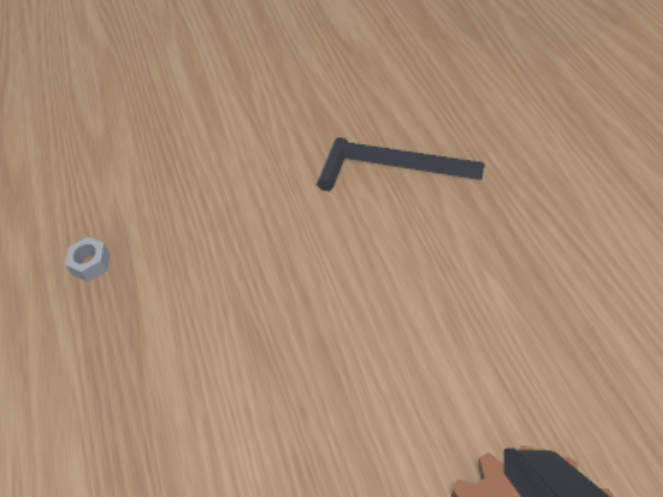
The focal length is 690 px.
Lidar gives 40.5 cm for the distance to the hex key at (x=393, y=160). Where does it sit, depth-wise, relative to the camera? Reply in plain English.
The camera sees the hex key at (x=393, y=160) at a depth of 40.5 cm.
